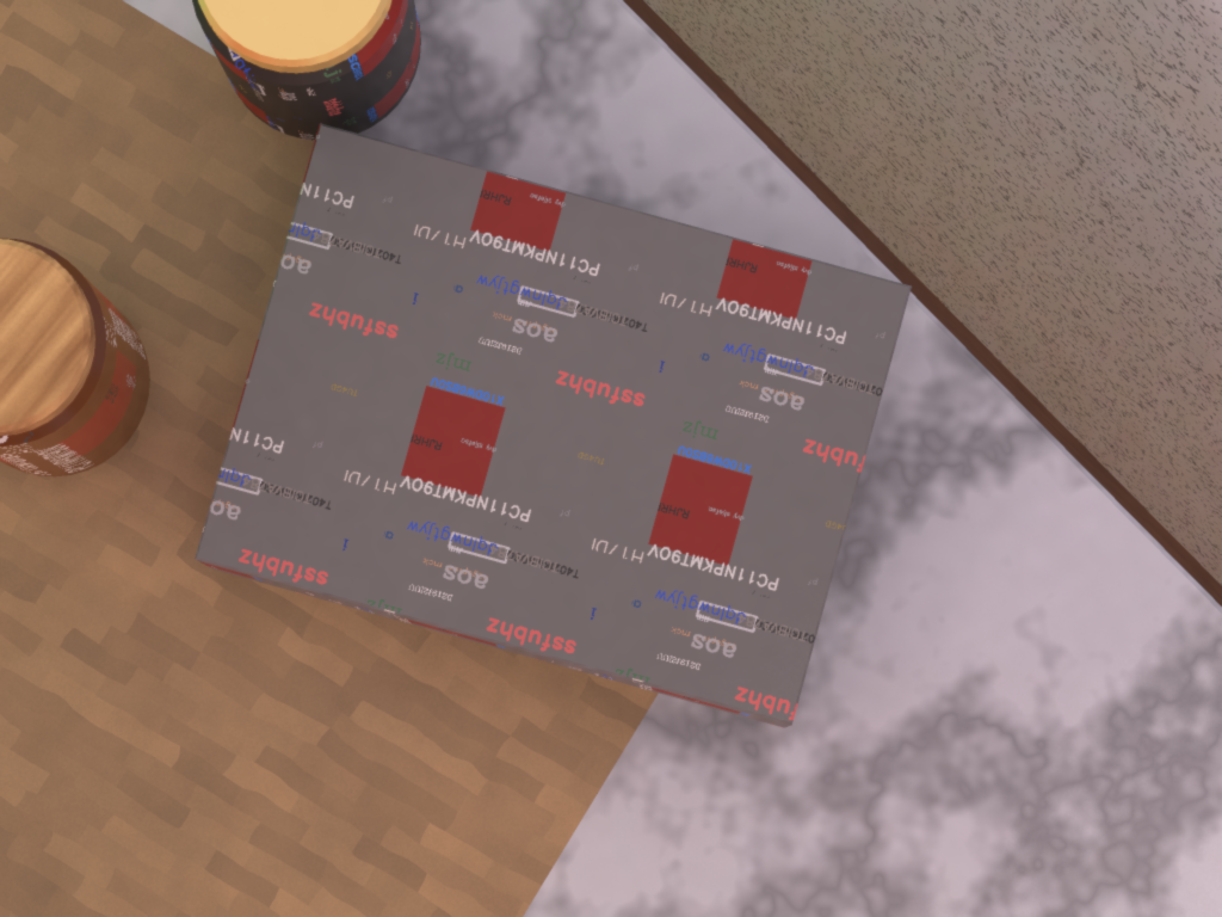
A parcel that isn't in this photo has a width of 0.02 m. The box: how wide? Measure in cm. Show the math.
Distance from the camera ~ 133.1 cm
Opposite edges: (257, 342), (850, 507)
Size in the image = sqrt((850 - 257)**2 + (507 - 342)**2) = 616 px
Focal length ~ 3860 px
Real size = distance from the camera * size in the image / focal length = 133.1 * 616 / 3860 = 21.2 cm
